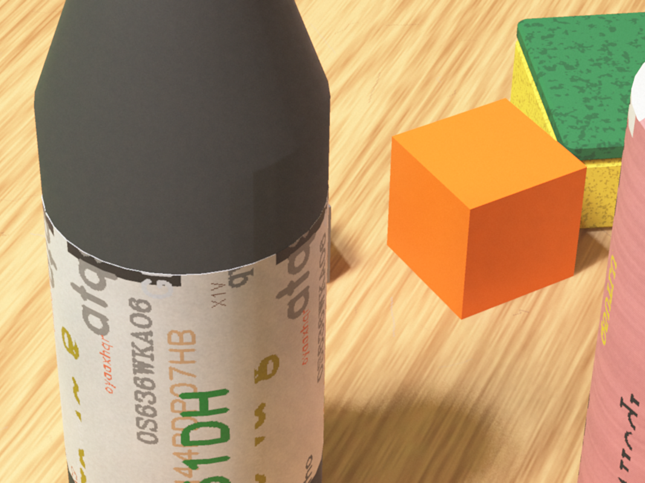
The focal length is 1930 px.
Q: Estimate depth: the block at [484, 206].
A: 52.7 cm.
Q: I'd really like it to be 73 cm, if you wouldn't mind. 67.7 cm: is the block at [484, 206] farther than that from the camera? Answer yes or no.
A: No.
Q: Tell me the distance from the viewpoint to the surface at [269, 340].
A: 40.1 cm.
